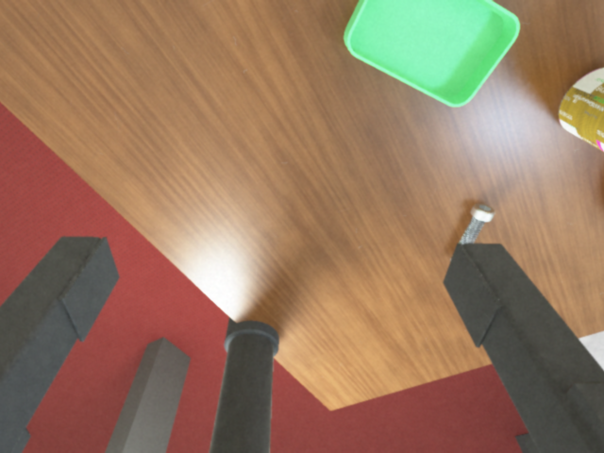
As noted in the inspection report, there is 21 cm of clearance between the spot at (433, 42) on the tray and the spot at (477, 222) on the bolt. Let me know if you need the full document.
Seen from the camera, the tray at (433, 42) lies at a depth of 33 cm.
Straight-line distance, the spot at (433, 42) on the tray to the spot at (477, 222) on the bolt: 21 cm.
